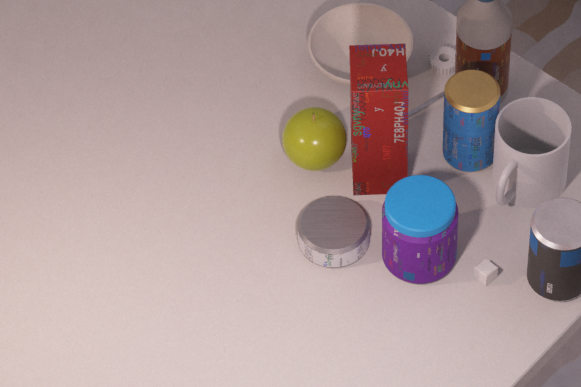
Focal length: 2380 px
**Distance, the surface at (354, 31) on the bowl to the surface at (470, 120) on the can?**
around 0.28 meters

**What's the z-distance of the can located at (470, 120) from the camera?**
around 2.79 meters

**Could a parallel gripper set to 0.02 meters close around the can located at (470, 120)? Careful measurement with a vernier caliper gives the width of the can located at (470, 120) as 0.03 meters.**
no

